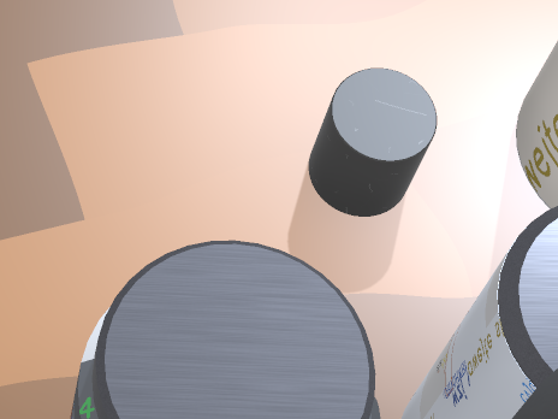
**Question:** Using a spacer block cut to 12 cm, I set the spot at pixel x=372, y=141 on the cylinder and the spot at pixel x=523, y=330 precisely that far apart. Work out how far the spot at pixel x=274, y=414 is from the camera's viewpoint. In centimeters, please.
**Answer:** Approximately 39.5 cm

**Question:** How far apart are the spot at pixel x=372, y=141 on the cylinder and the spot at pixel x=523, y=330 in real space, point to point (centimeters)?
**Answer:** 12 cm

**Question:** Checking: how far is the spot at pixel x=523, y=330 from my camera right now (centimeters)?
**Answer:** Approximately 41.2 cm

